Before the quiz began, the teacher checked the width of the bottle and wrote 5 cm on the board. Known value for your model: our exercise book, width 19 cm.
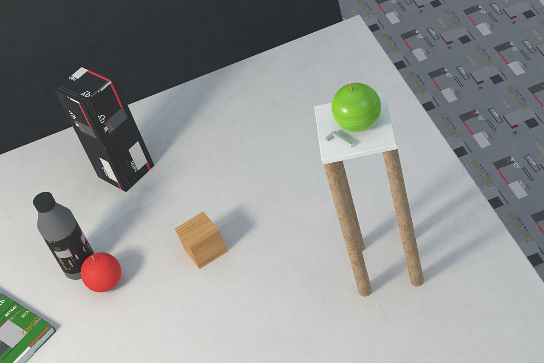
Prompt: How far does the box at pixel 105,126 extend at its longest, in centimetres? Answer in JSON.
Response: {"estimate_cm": 20}

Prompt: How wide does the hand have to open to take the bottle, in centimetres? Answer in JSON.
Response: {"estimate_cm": 5}

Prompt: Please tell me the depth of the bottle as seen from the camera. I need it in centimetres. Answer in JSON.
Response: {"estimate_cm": 140}

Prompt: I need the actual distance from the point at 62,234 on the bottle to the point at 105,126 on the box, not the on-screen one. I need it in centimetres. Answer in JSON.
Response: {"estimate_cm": 18}

